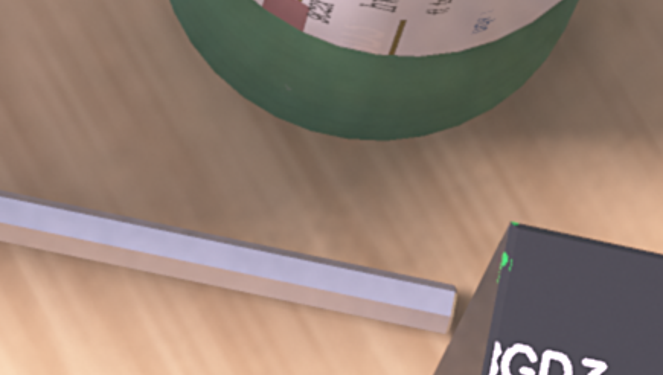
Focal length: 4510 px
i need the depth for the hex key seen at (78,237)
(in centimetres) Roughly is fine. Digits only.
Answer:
60
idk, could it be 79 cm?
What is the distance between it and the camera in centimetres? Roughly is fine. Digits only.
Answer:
60
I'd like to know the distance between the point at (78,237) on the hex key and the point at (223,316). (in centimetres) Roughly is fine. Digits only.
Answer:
2
